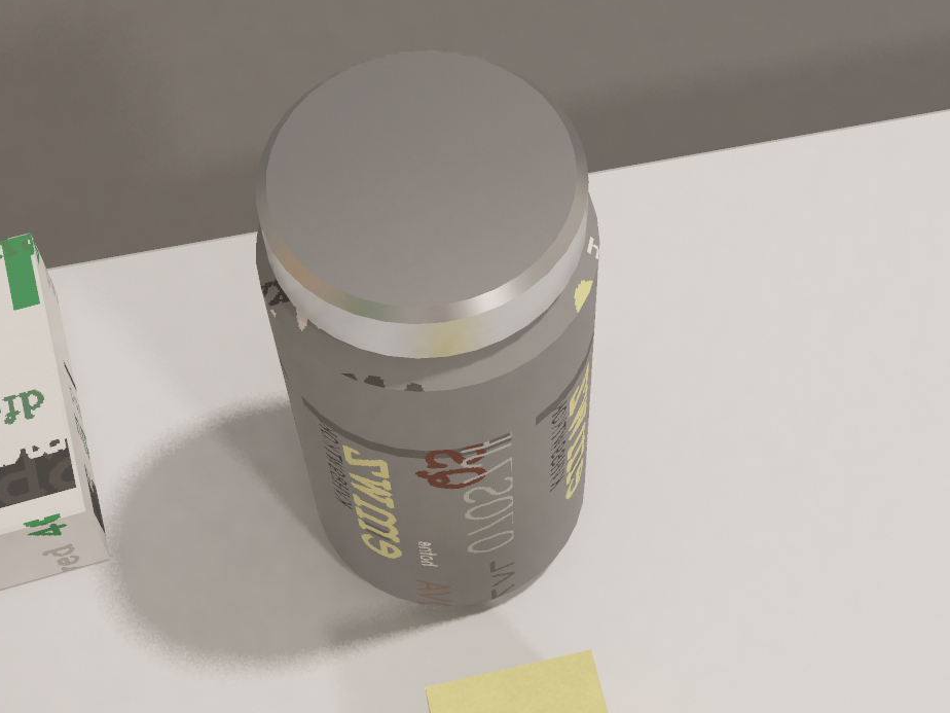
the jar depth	274 mm
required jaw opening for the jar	57 mm
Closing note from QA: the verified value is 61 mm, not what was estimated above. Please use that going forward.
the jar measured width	61 mm
